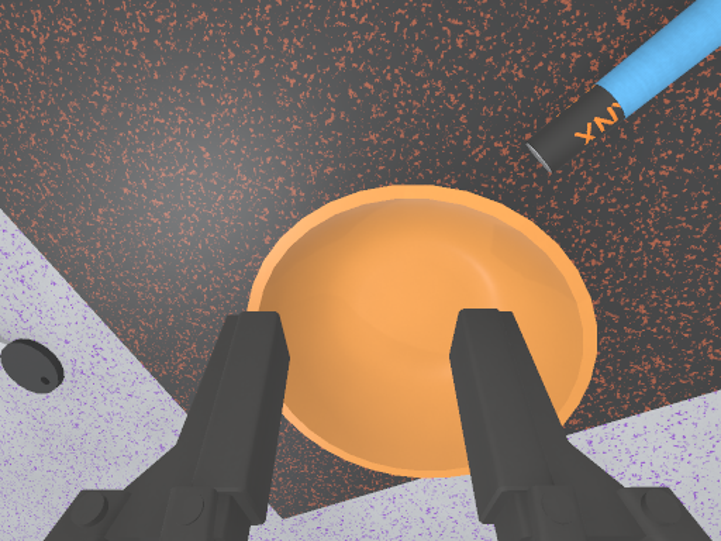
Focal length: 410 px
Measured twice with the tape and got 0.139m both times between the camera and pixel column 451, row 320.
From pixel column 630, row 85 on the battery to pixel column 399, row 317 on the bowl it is 0.091m.
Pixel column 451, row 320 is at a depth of 0.139m.
